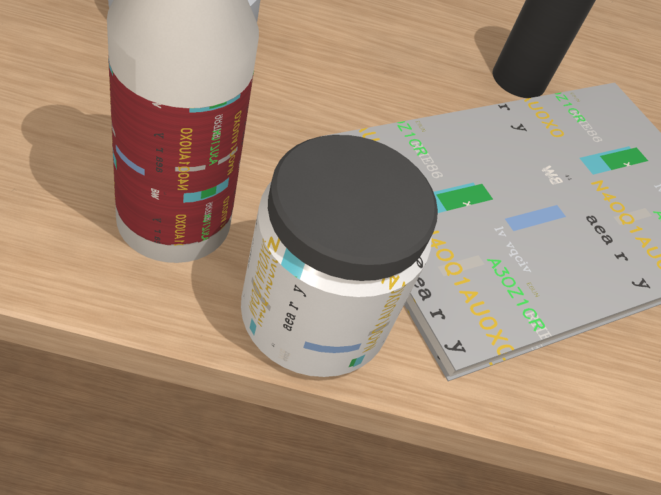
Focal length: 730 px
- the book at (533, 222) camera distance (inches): 16.9
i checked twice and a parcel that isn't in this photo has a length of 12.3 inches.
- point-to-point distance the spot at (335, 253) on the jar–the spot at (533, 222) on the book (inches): 7.6
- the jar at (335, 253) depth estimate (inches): 11
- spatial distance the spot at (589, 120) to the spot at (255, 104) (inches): 9
